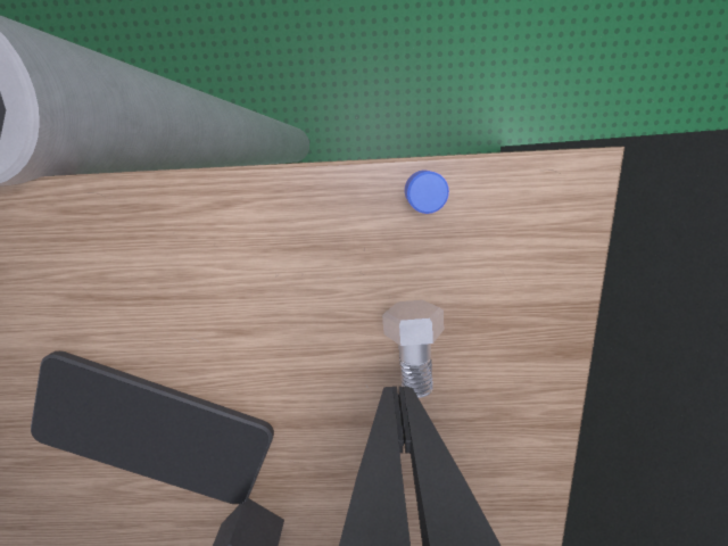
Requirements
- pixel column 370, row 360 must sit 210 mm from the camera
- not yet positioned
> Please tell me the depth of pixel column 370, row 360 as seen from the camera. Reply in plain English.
I'd say 244 mm.
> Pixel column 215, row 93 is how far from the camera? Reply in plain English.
About 959 mm.
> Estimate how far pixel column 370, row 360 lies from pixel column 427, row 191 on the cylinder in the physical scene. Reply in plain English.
The distance is about 117 mm.
